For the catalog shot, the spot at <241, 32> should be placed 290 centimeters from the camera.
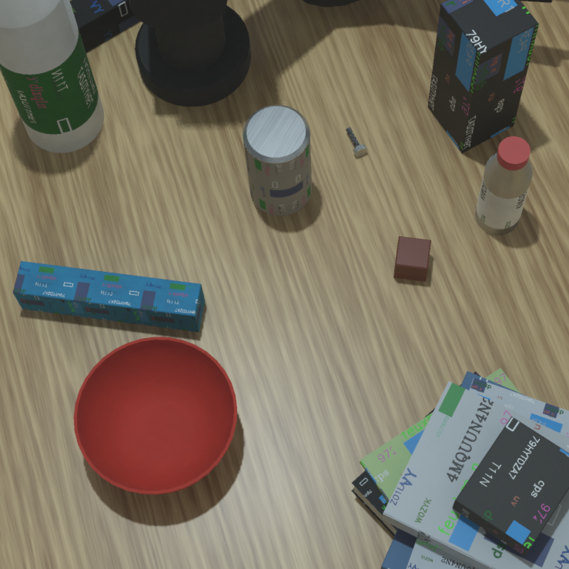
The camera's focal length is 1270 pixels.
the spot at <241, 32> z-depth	138.9 centimeters
